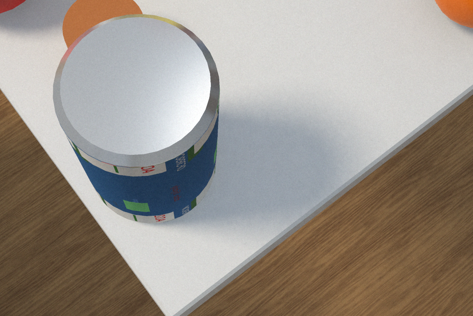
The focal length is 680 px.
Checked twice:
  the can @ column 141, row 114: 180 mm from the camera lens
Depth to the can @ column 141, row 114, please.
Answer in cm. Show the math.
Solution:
Depth ≈ 18.0 cm (as stated)
There's nothing to calculate: the depth is 18.0 cm.
